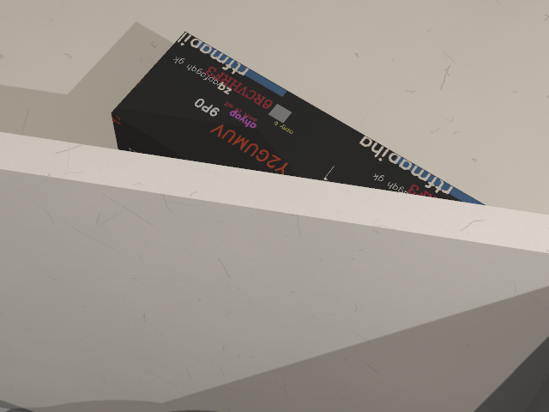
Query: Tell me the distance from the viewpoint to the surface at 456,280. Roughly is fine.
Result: 25 centimetres
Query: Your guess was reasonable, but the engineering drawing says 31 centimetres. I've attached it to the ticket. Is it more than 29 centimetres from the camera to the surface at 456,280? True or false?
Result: True
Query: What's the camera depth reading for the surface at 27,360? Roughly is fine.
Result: 43 centimetres
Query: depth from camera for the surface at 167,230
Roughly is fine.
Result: 31 centimetres
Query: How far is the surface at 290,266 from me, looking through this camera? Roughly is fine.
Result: 32 centimetres
